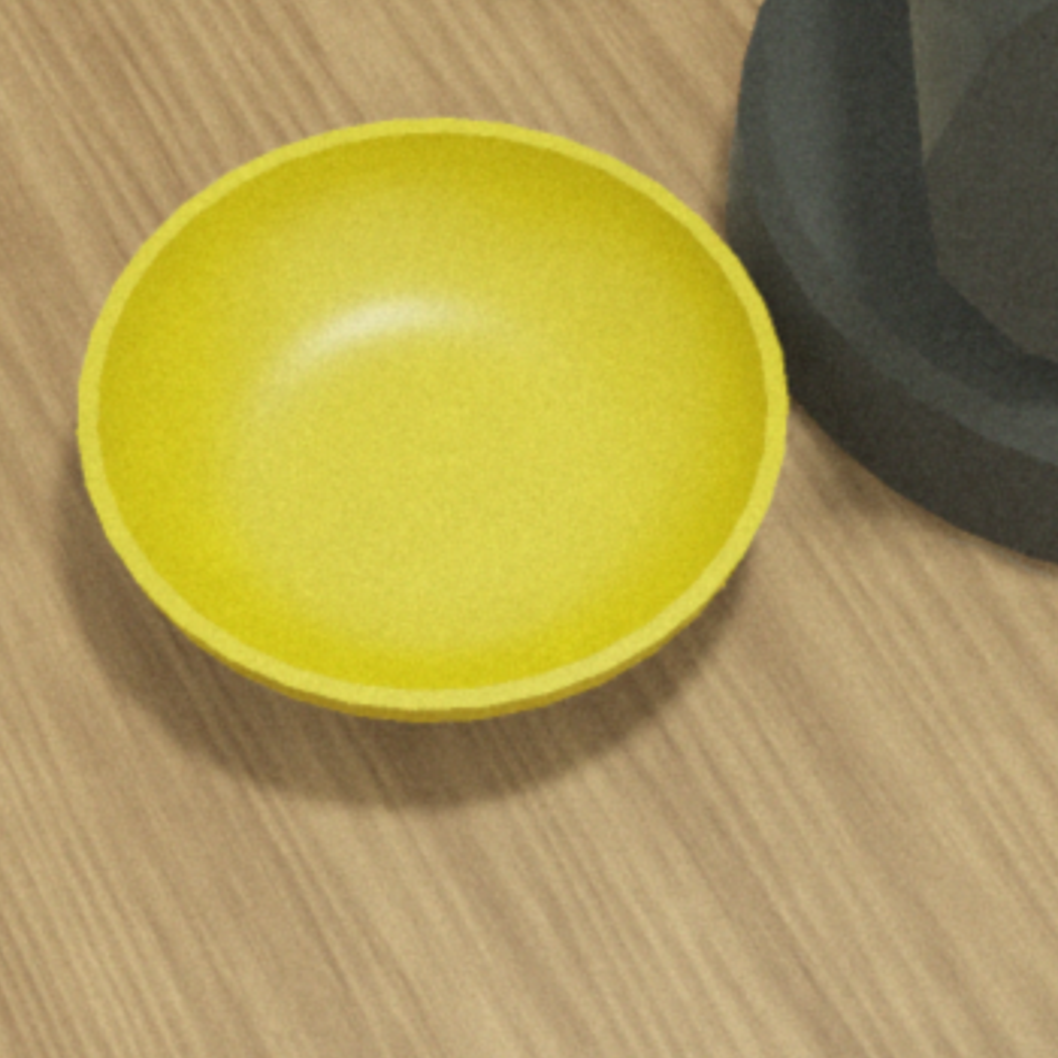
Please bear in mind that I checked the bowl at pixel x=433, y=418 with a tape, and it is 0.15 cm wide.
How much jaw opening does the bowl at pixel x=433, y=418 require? That 0.15 cm doesn't fit this picture. I'd estimate 10.9 cm.
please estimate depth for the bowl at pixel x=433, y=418 42 cm.
